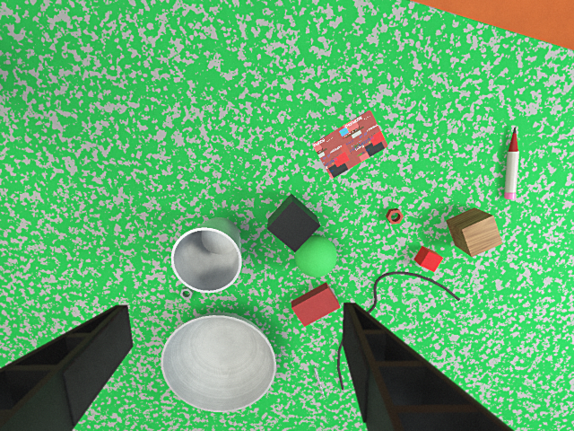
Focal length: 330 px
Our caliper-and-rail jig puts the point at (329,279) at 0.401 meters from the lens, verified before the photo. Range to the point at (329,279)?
0.401 meters
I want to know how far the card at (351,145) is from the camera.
0.358 meters
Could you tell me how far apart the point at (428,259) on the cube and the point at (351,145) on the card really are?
0.157 meters
